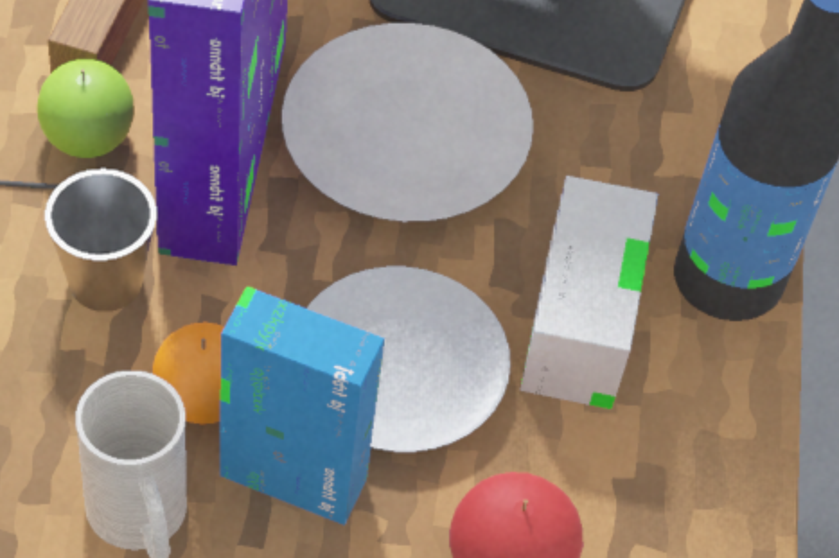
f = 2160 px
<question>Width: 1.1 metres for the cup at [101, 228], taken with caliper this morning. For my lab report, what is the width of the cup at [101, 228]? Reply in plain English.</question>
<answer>1.1 metres can't be right. It looks like about 0.07 metres.</answer>
